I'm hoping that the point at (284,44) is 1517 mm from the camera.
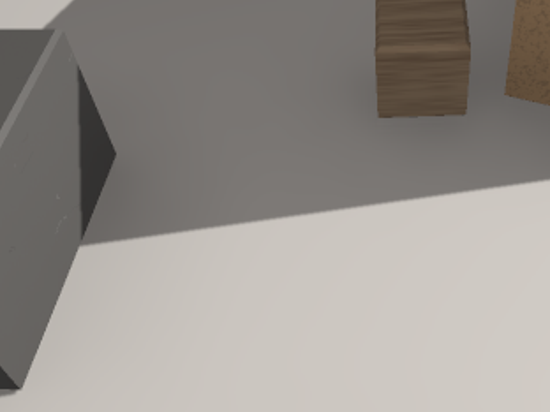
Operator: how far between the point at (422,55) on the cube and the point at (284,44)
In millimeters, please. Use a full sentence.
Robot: The direct distance between the point at (422,55) on the cube and the point at (284,44) works out to 52 mm.
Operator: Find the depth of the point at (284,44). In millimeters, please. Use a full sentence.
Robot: The distance from the camera to the point at (284,44) is 213 mm.
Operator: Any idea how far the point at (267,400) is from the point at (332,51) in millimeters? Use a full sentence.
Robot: The distance from the point at (267,400) to the point at (332,51) is 104 mm.
